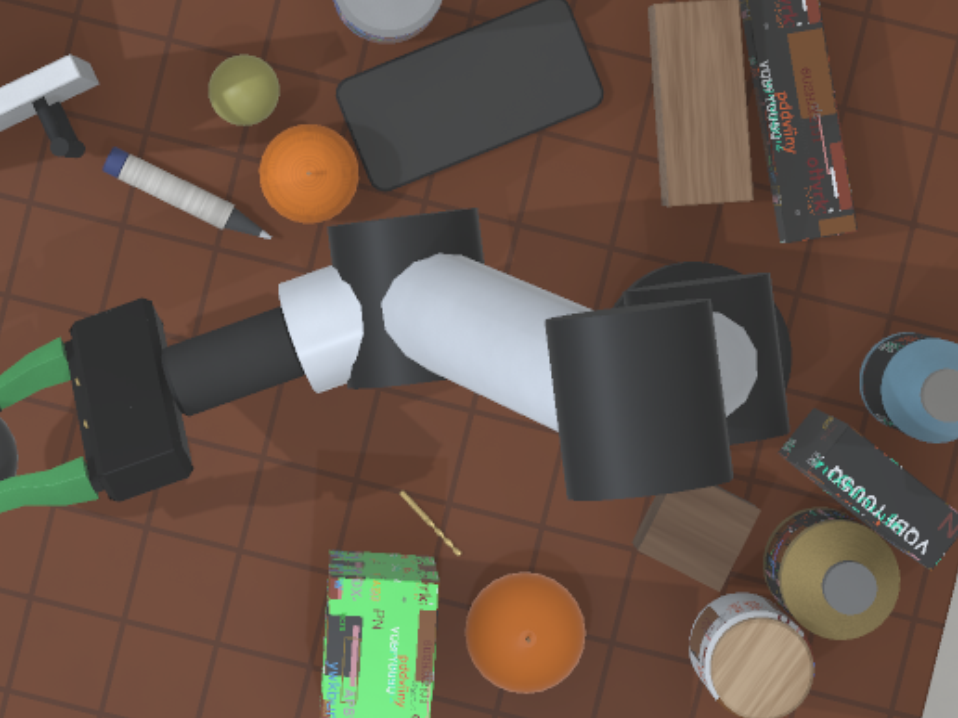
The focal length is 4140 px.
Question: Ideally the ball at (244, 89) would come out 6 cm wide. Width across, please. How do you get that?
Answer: Distance ≈ 247.4 cm
Edges: (219, 66), (268, 114)
Apparent size = sqrt((268 - 219)^2 + (114 - 66)^2) = 69 px
Physical size = distance * apparent size / focal length = 247.4 * 69 / 4140 = 4.1 cm
